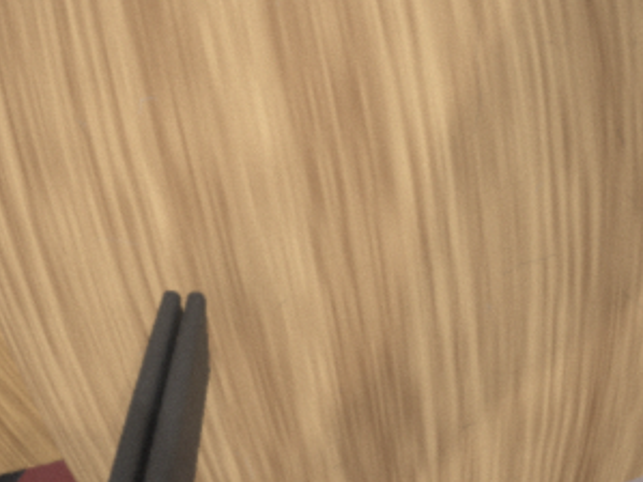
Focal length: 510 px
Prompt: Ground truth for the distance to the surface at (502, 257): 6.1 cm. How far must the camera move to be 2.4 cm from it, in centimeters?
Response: 3.7 cm

